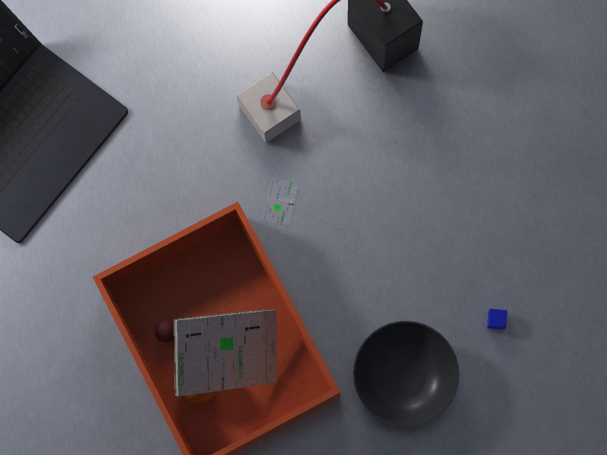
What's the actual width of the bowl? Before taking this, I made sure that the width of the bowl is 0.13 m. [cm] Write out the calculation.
True span = 13.0 cm (your figure)
There's nothing to calculate: the width is 13.0 cm.
